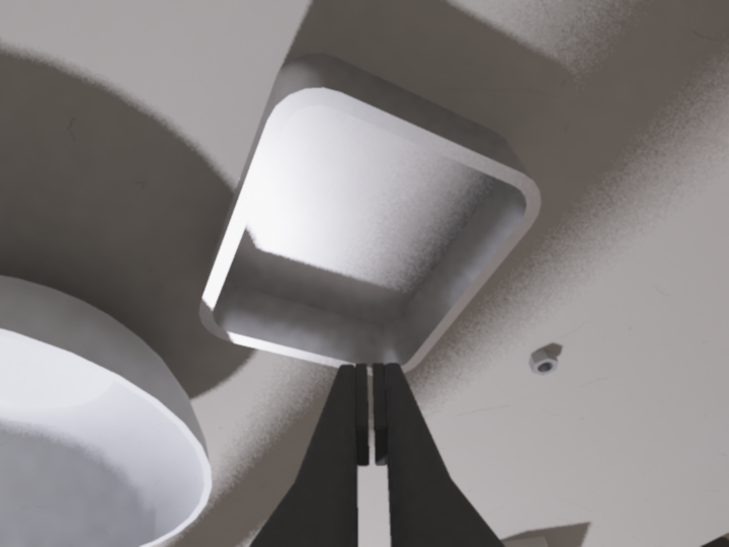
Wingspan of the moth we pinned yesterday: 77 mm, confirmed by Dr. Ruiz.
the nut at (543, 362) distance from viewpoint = 263 mm
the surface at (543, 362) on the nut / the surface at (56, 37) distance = 250 mm
